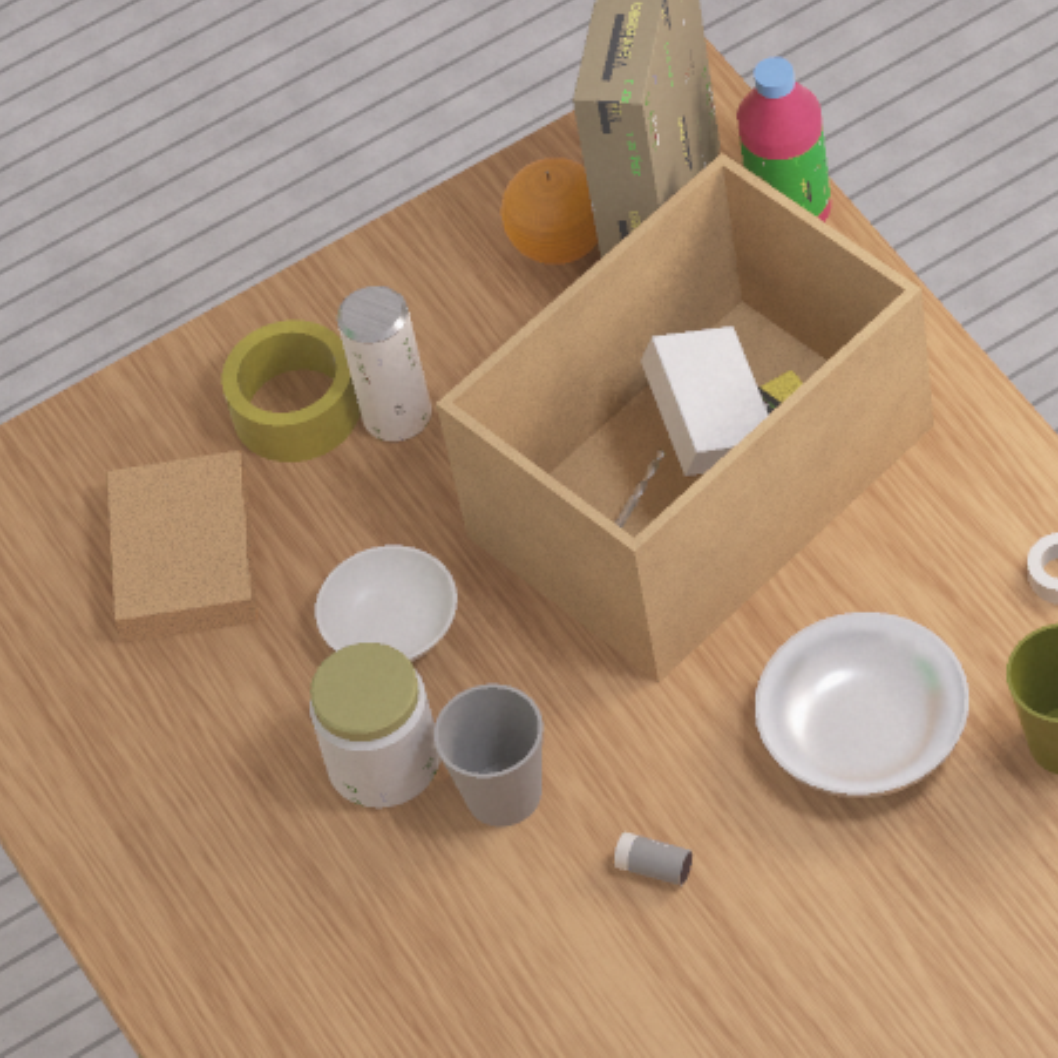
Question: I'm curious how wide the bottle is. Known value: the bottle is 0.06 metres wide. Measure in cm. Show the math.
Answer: True size = 6.0 cm (as stated)
Answer: 6.0 cm
